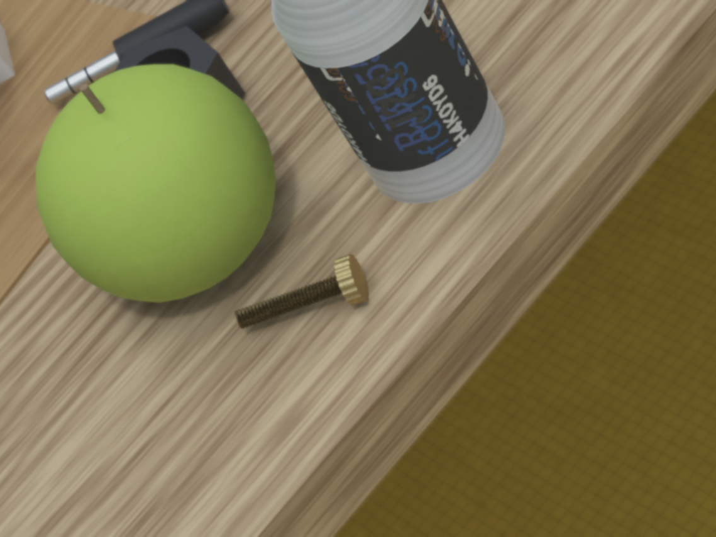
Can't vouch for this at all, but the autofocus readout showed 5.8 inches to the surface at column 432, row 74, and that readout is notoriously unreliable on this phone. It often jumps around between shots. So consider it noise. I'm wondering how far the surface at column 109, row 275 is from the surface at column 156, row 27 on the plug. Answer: Approximately 5.2 inches
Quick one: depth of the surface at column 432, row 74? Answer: Approximately 20.8 inches
